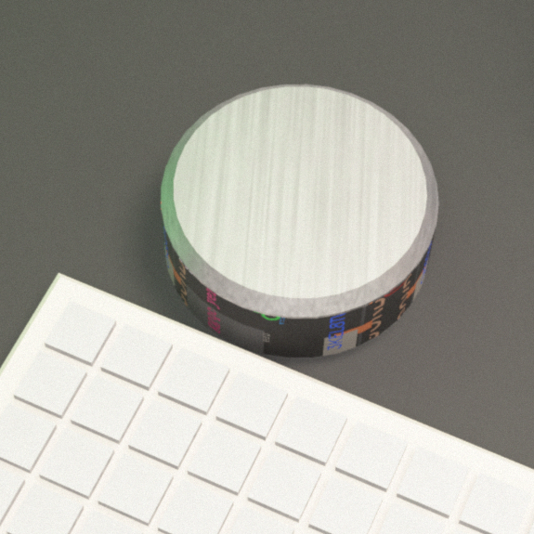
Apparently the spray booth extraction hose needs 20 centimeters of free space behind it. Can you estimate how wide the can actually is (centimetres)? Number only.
8
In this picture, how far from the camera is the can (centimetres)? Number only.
45
